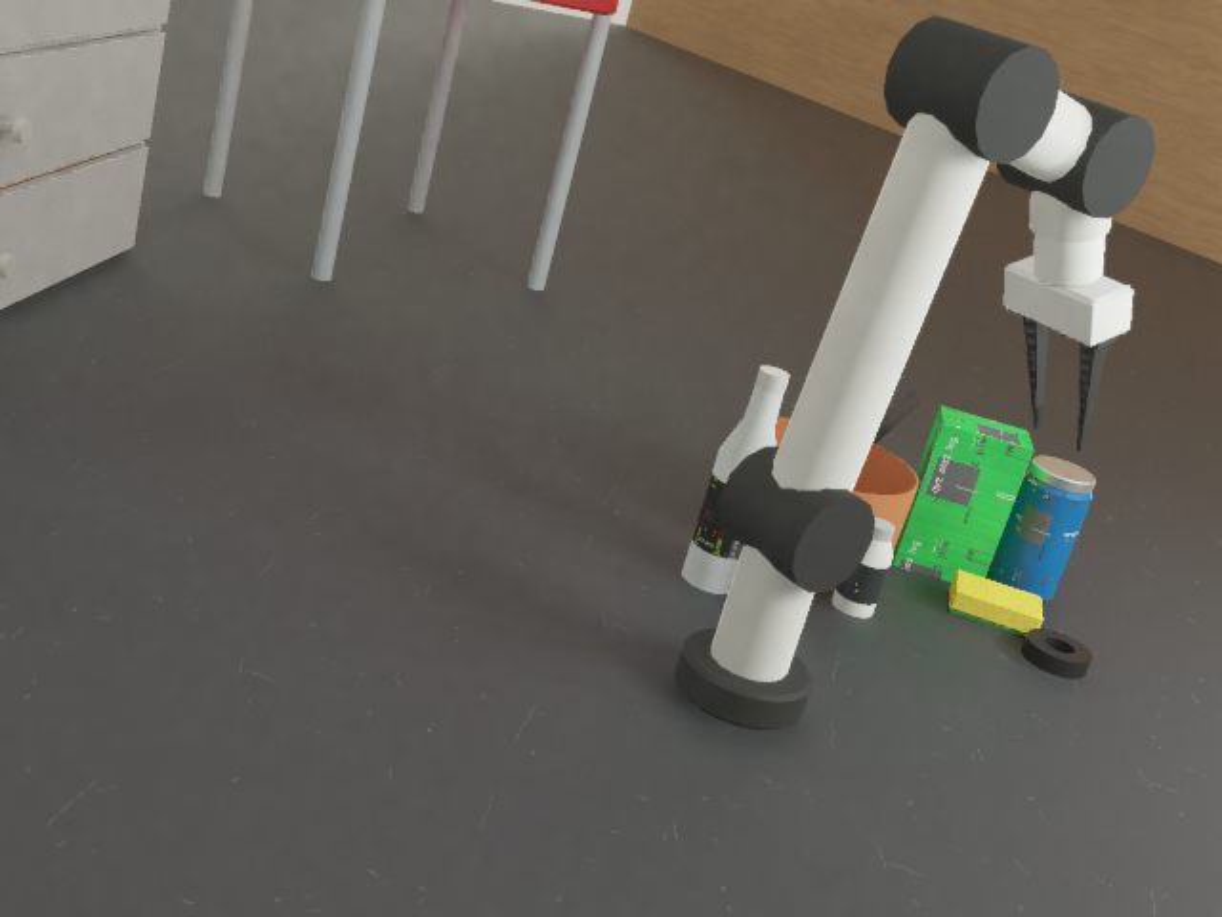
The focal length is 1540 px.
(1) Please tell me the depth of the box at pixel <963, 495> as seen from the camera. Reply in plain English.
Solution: Around 1.7 metres.
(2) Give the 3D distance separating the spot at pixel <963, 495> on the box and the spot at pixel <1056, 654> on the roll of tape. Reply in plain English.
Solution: I'd say 0.21 metres.
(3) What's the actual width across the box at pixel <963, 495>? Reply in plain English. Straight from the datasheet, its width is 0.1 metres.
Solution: You said it's 0.1 metres.
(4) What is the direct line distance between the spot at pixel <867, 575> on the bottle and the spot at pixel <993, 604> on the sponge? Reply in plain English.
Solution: Straight line: 0.16 metres.
